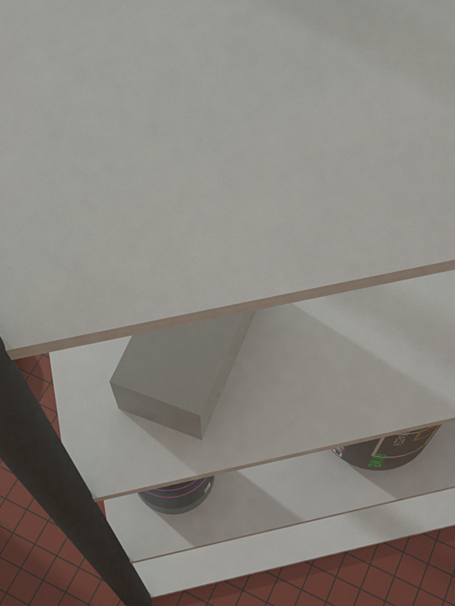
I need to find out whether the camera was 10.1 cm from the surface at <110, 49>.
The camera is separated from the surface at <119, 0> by 25.4 cm.
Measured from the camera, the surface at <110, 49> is 24.5 cm away.
